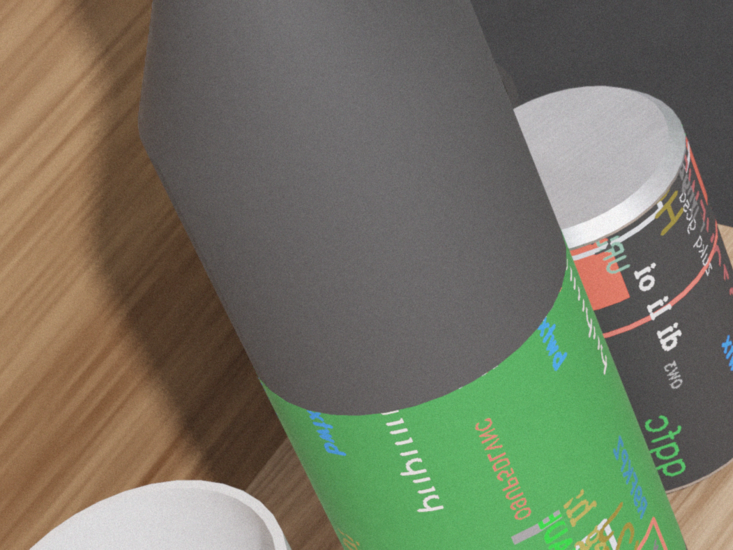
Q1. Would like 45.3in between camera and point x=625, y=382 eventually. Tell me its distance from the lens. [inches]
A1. Relative to the camera, point x=625, y=382 sits at a depth of 34.9in.

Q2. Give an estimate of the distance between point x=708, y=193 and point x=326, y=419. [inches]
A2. Between point x=708, y=193 and point x=326, y=419, the distance is 69.8in.

